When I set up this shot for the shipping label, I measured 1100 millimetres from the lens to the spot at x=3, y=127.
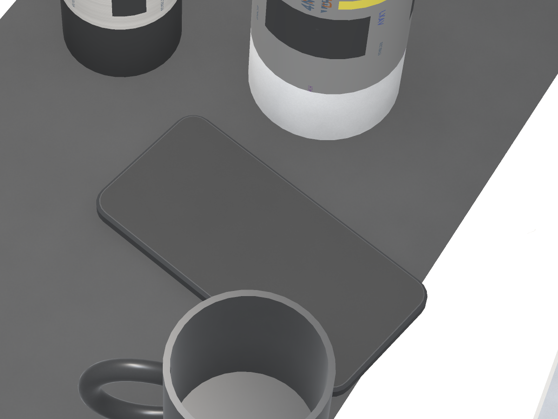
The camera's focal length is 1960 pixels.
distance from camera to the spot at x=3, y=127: 1100 millimetres
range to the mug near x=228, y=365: 1015 millimetres
